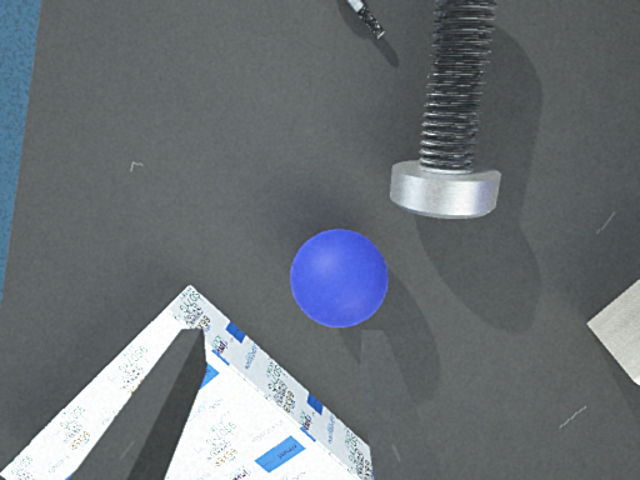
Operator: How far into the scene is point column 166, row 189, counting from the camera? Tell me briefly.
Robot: The depth of point column 166, row 189 is 19.4 cm.
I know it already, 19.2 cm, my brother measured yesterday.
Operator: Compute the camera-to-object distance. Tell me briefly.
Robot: The distance between the lens and point column 166, row 189 is 19.2 cm.
